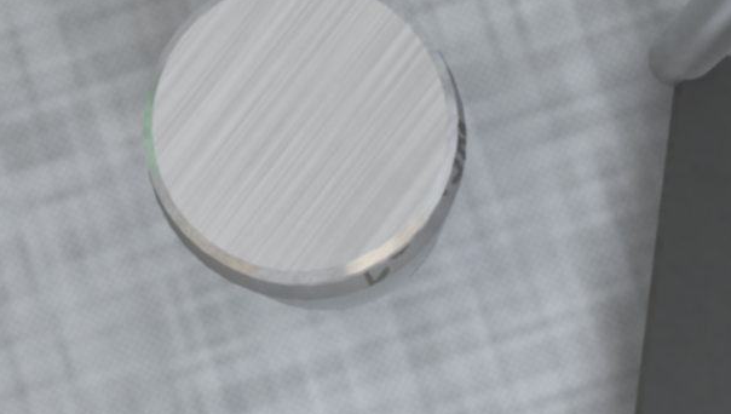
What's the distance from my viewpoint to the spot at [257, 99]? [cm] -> 26 centimetres
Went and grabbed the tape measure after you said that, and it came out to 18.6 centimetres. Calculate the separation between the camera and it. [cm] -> 18.6 centimetres
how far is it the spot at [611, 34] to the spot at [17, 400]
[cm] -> 12.3 centimetres
